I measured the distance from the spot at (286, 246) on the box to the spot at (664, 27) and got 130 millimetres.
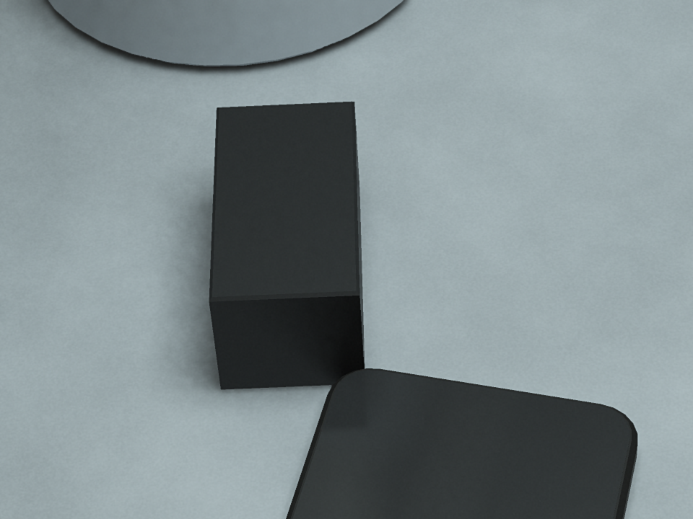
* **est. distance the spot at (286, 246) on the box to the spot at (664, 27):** 130 millimetres
